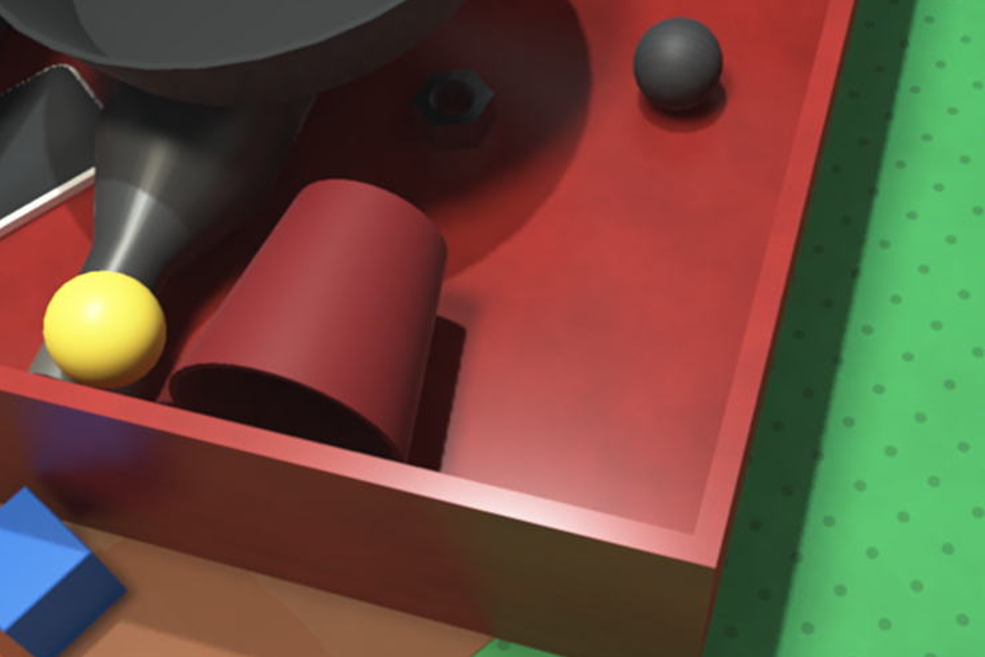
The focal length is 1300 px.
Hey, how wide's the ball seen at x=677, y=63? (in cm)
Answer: I'd estimate 3.9 centimetres.
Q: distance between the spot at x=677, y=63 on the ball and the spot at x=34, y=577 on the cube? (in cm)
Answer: That's roughly 33.4 centimetres.
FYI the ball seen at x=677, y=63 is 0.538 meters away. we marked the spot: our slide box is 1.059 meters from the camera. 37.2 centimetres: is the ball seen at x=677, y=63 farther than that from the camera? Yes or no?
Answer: Yes.
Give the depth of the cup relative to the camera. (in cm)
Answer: 43.2 centimetres.
